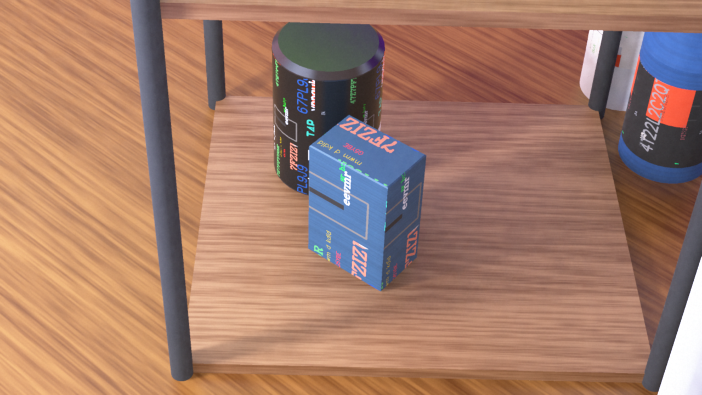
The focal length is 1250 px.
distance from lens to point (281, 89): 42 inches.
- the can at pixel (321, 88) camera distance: 41 inches
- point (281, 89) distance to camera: 42 inches
